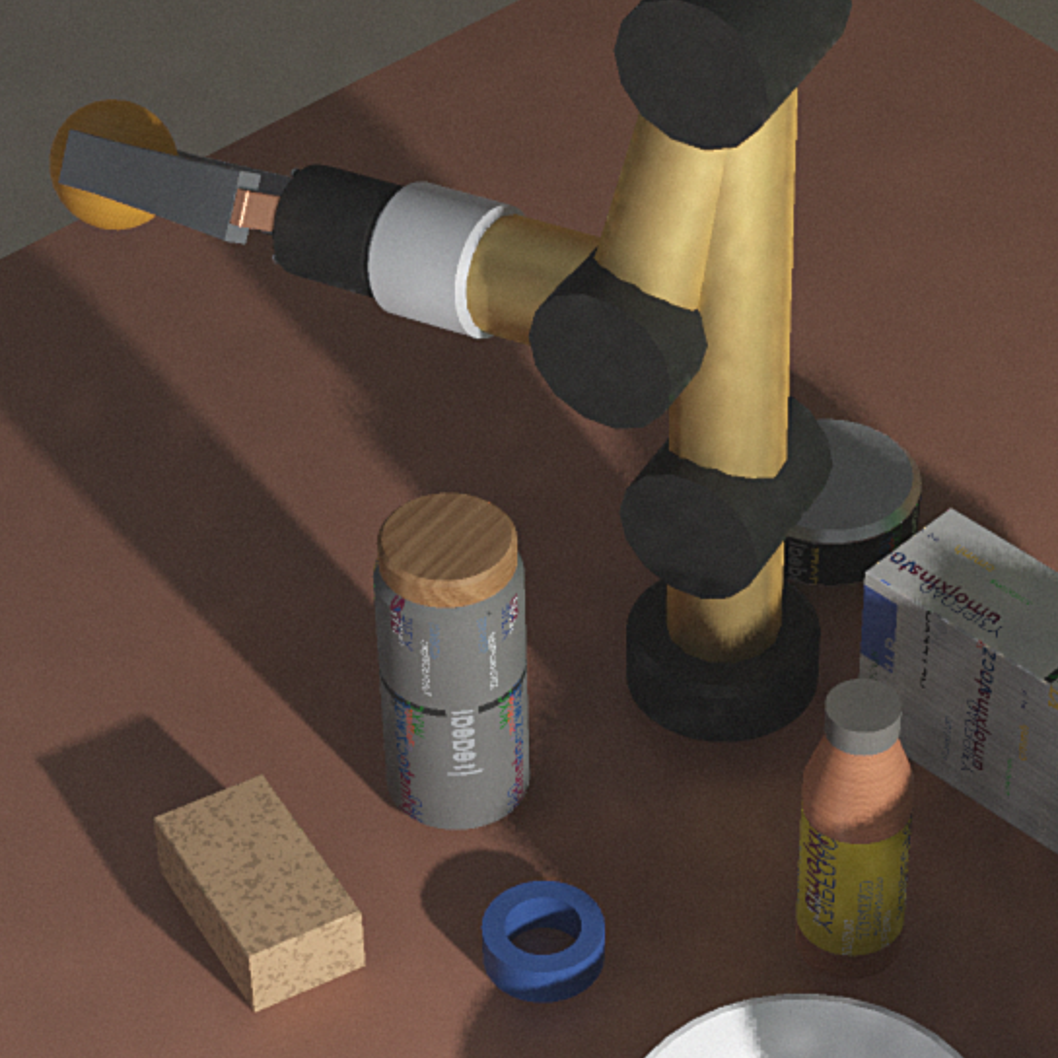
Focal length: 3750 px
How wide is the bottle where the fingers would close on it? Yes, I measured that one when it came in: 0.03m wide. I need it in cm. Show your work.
True size = 3.0 cm (given)
There's nothing to calculate: the width is 3.0 cm.
